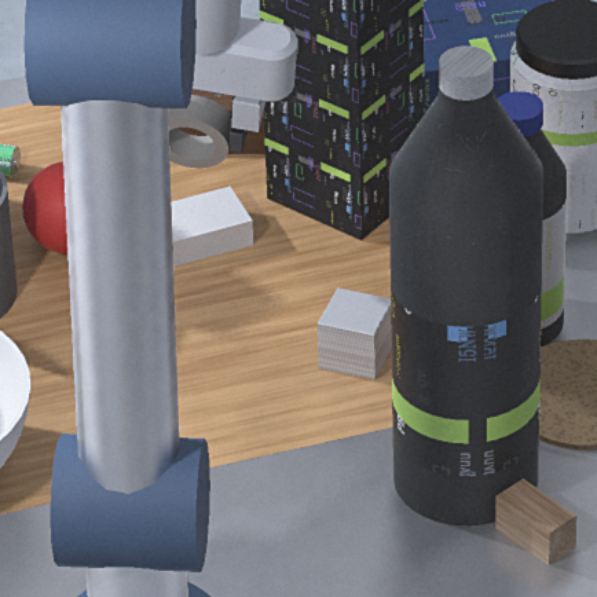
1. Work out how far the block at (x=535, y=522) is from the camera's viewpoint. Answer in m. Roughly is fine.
~2.2 meters
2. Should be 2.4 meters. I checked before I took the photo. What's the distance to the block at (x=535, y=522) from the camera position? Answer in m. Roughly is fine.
2.4 meters
